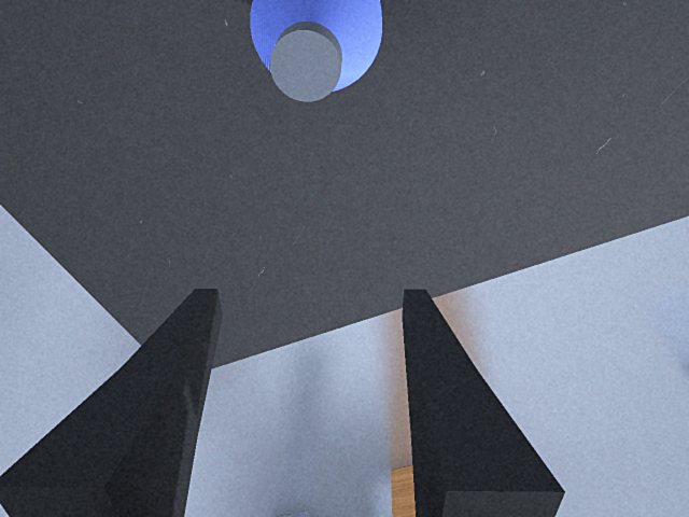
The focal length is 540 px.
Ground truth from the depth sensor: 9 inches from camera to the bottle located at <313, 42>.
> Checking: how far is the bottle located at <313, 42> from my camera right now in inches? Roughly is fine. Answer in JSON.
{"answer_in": 9}
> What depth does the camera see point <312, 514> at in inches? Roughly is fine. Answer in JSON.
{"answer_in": 107}
